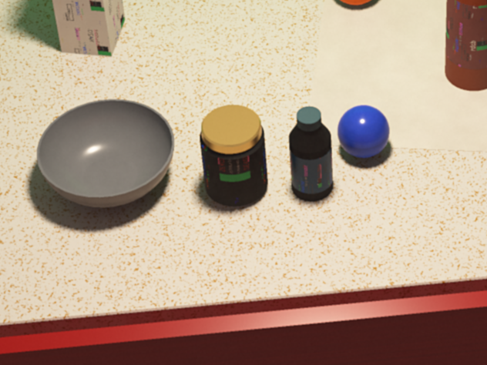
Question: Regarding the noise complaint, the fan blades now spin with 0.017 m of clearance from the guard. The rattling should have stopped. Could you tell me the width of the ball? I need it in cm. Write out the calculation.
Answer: Depth ≈ 214.0 cm
Edge pixels: (344, 149), (381, 112)
Size in pixels = sqrt((381 - 344)^2 + (149 - 112)^2) = 52 px
Focal length ≈ 1720 px
Physical size = depth * size in pixels / focal length = 214.0 * 52 / 1720 = 6.5 cm
